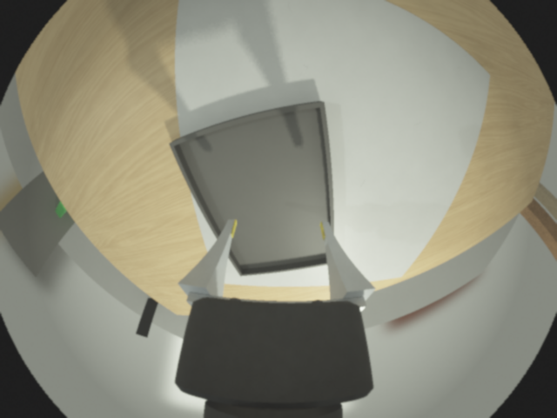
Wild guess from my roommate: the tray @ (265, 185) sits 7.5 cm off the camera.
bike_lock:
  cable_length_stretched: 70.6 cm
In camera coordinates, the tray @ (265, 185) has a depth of 15.6 cm.
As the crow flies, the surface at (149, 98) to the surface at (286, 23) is 12.1 cm.
